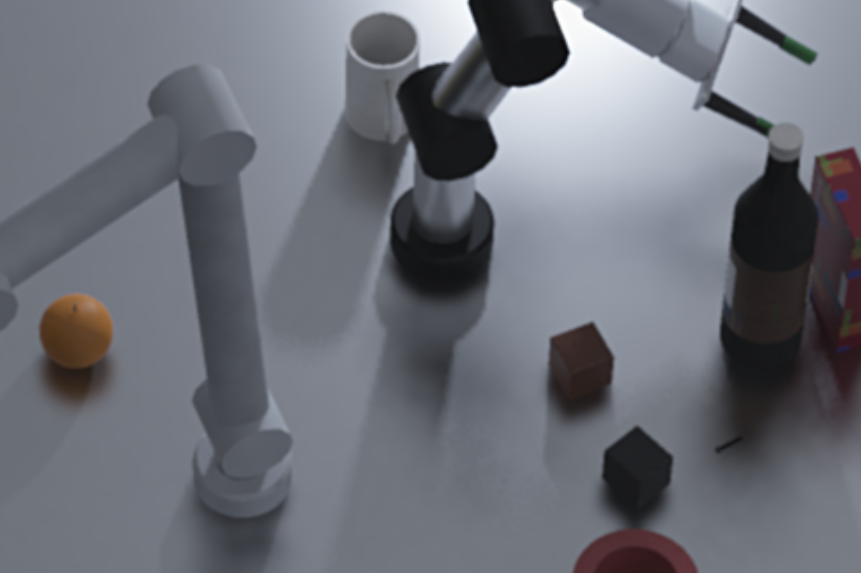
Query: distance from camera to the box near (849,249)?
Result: about 4.77 m
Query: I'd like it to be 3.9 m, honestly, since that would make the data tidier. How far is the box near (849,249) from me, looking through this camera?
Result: about 4.77 m
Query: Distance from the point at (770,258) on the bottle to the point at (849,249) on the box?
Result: about 0.08 m
